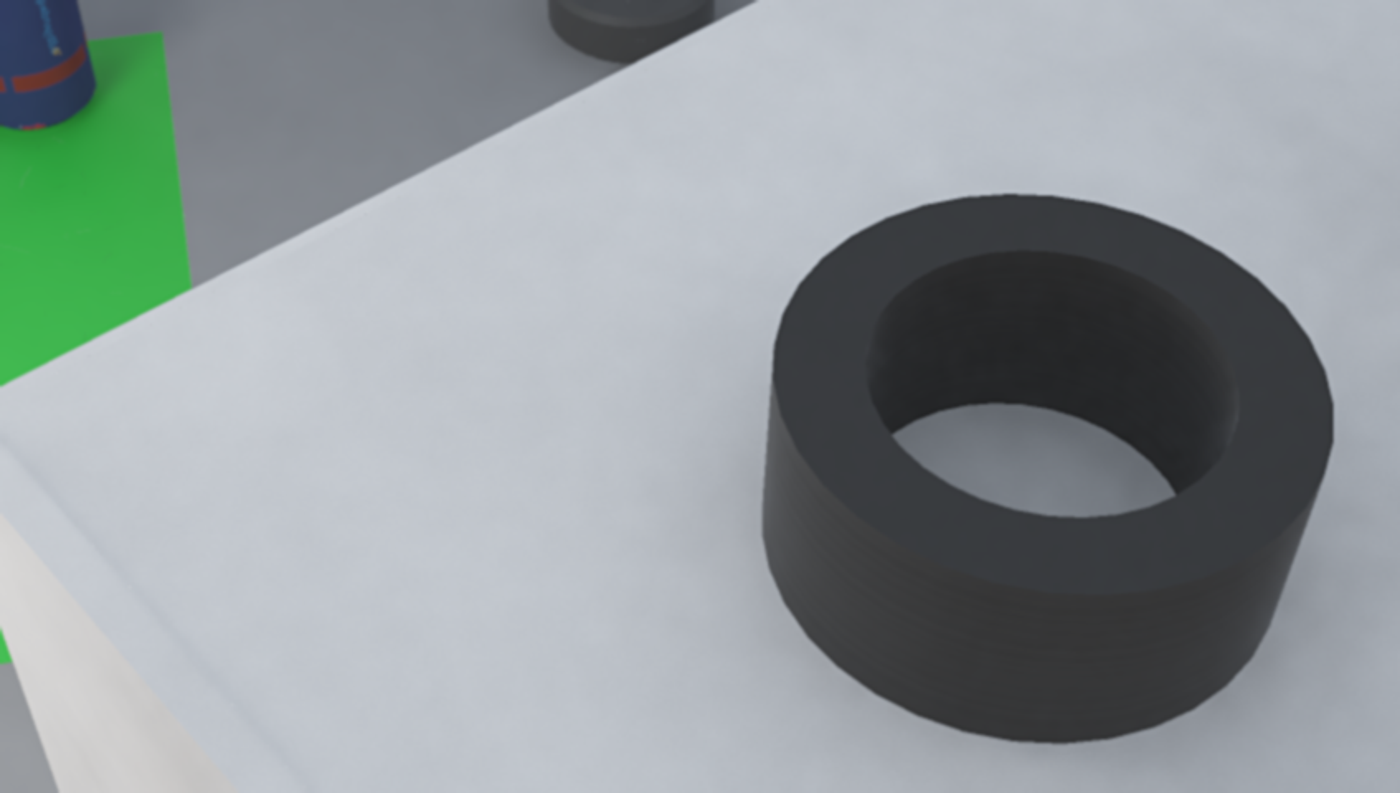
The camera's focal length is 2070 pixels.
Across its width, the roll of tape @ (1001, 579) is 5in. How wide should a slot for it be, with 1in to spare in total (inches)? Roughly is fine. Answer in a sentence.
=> That comes to 6in.
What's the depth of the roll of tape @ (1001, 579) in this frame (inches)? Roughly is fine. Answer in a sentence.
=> That's 18in.
